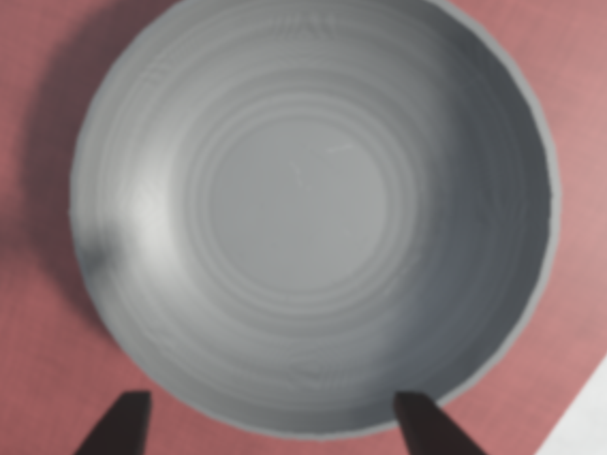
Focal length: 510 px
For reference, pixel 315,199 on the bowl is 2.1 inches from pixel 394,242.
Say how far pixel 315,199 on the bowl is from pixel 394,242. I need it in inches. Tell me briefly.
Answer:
The 3D distance between pixel 315,199 on the bowl and pixel 394,242 comes to 2.1 inches.
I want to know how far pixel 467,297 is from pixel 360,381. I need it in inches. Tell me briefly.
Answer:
Straight-line distance, pixel 467,297 to pixel 360,381: 3 inches.
